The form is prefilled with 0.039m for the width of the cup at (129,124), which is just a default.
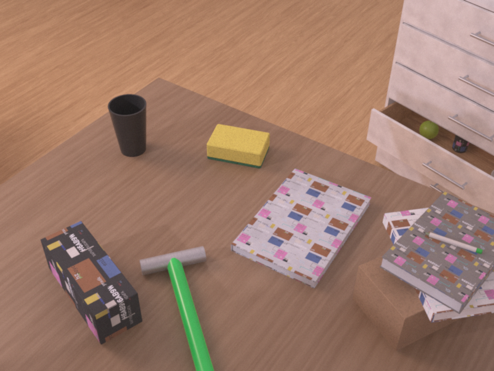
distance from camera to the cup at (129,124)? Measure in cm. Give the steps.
Physical size ≈ 6.3 cm
Opposite edges: (113, 125), (145, 125)
Apparent size = 145 - 113 = 32 px
Focal length ≈ 640 px
Depth = focal length × physical size / apparent size = 640 × 6.3 / 32 = 126.0 cm
